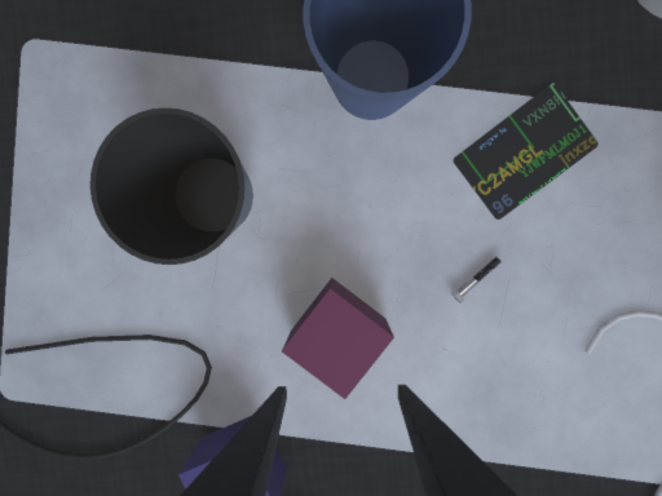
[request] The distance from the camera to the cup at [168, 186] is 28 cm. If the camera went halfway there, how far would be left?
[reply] 14 cm.
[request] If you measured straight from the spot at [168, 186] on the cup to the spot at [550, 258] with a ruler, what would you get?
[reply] Approximately 26.2 cm.
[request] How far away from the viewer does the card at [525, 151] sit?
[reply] Approximately 28.5 cm.
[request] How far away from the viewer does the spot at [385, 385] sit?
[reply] Approximately 29.9 cm.
